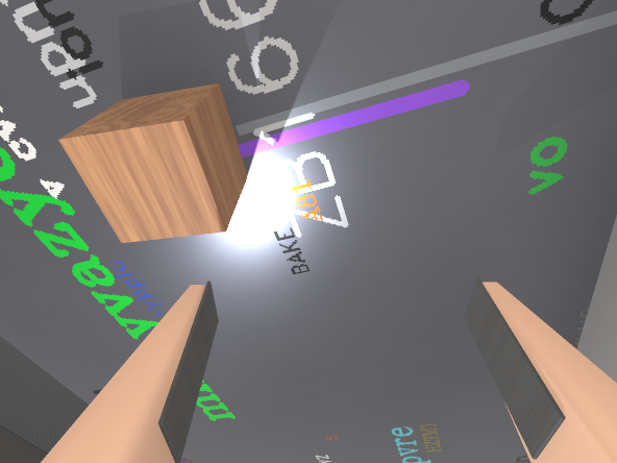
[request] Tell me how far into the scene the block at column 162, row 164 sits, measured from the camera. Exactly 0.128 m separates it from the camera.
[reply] It's 0.128 m away.
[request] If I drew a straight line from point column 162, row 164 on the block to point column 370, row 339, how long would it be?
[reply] It comes to 0.191 m.
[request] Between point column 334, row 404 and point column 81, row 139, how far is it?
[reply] I get 0.283 m.
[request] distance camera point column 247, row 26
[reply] The depth is 0.141 m.
